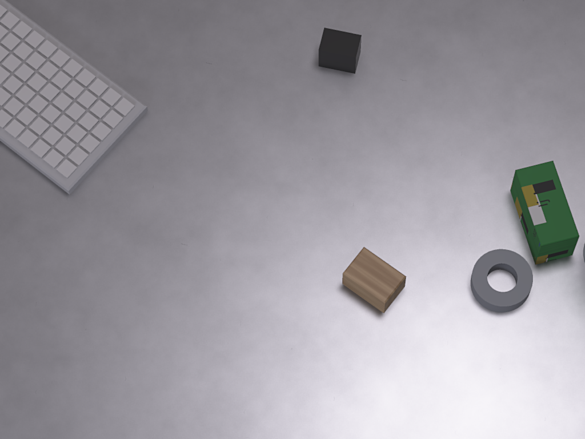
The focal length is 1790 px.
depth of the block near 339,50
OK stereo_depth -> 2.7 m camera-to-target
It's 2.7 m away.
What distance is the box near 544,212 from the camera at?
That's 2.57 m.
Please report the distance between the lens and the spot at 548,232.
That's 2.56 m.
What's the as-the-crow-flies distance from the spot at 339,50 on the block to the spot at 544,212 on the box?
It comes to 0.4 m.
